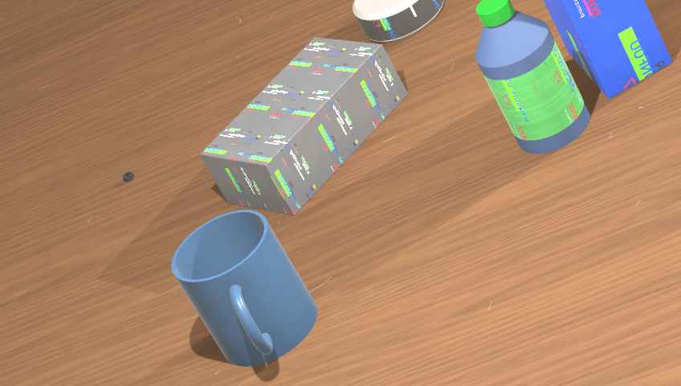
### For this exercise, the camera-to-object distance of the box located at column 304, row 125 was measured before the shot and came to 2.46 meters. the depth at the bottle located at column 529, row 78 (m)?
About 2.31 meters.

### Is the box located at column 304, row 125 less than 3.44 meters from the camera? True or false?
True.

